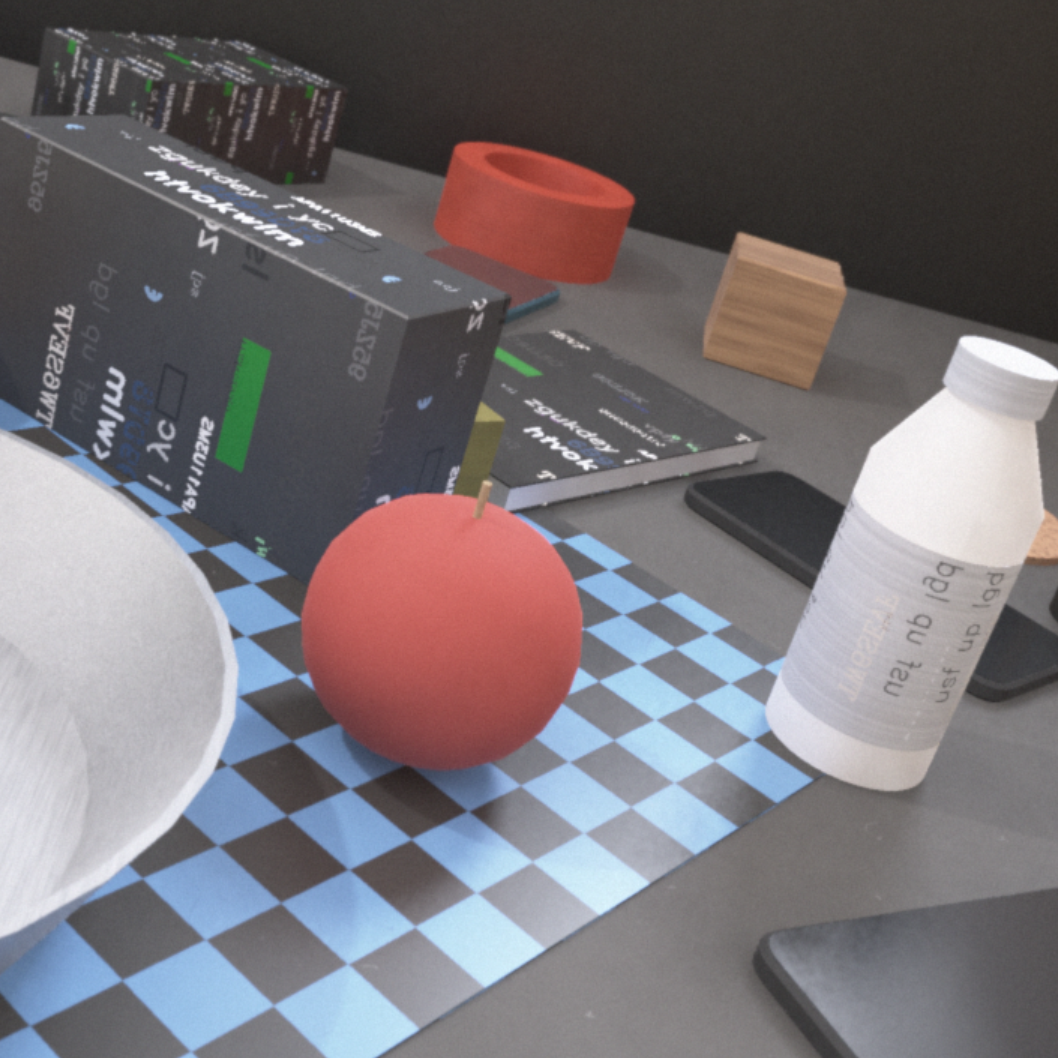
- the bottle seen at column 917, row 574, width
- roughly 0.052 metres
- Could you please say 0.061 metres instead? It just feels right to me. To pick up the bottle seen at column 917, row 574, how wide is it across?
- roughly 0.052 metres
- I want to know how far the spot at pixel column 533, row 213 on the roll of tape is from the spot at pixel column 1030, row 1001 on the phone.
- roughly 0.572 metres
